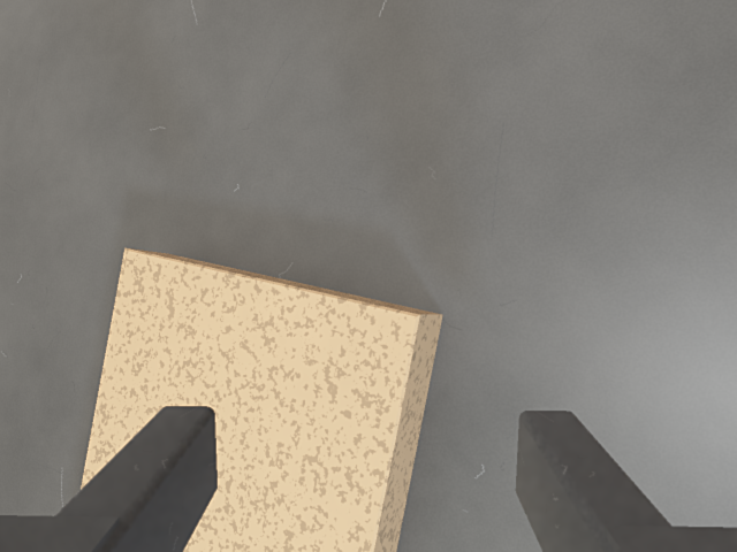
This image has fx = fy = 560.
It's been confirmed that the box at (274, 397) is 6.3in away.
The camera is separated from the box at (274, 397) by 6.3in.
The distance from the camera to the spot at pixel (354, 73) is 7.1in.
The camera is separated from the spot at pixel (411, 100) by 6.7in.
